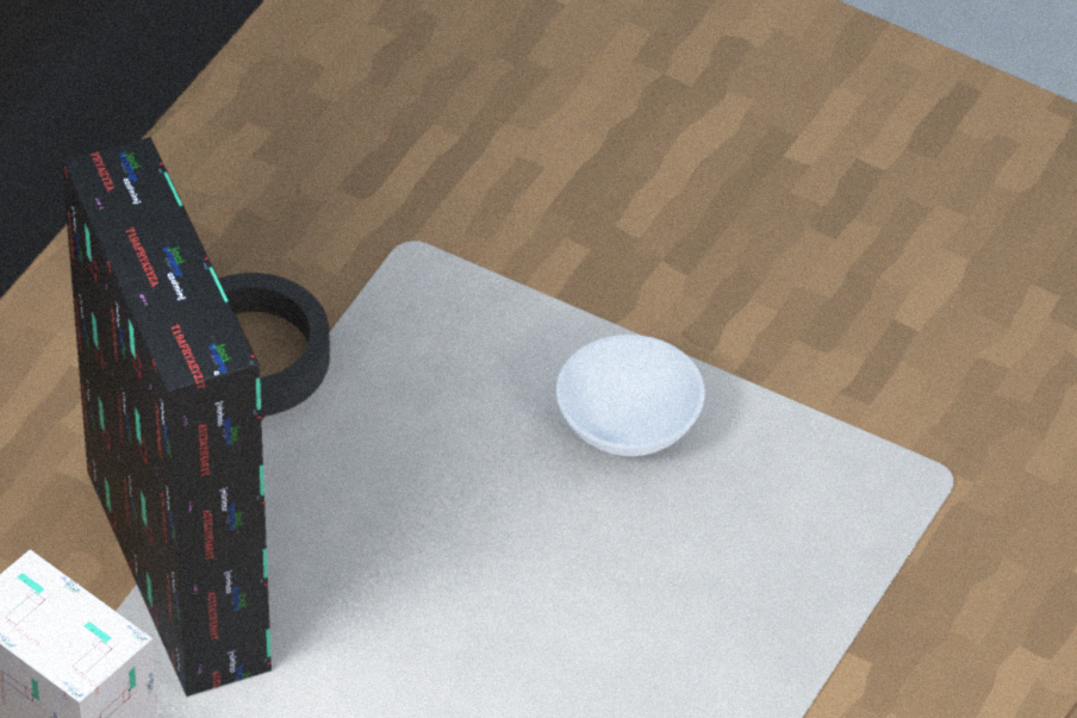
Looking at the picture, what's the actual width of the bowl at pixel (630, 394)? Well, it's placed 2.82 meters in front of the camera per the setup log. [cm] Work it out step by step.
Depth = 282.0 cm, as given
Edge pixels: (556, 395), (703, 395)
Apparent span = 703 − 556 = 147 px
Focal length ≈ 5210 px
True span = depth × apparent span ÷ focal length = 282.0 × 147 ÷ 5210 = 8.0 cm
